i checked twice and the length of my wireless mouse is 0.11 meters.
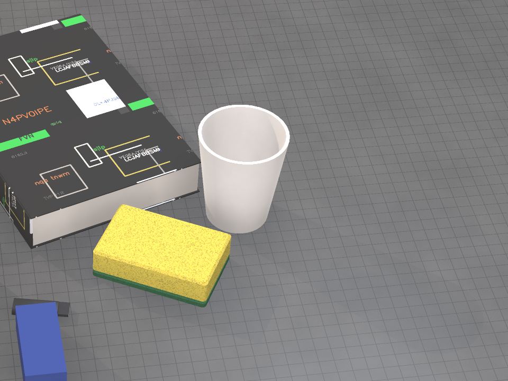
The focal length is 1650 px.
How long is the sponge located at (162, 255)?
It's 0.11 meters long.
